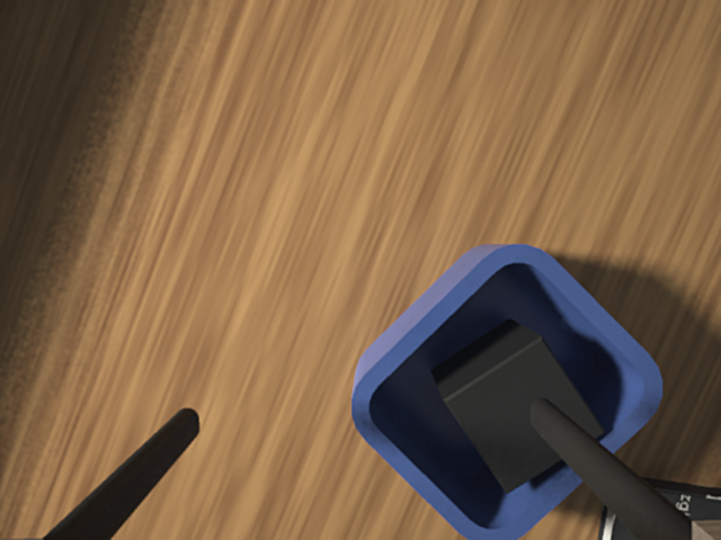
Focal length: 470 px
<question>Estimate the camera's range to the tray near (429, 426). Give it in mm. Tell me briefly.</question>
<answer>Approximately 223 mm.</answer>
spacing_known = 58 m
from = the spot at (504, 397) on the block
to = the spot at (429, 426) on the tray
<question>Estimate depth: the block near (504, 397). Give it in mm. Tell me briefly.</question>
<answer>Somewhere near 177 mm.</answer>
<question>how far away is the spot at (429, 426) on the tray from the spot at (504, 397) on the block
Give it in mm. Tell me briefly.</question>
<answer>58 m can't be right. It looks like about 58 mm.</answer>
